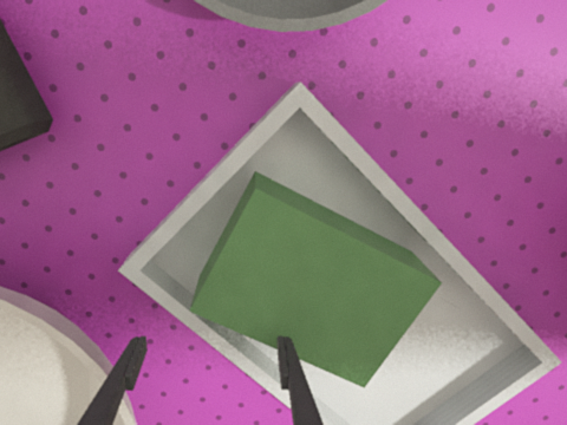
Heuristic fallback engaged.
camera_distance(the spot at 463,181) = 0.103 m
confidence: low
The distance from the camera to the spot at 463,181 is 0.145 m.
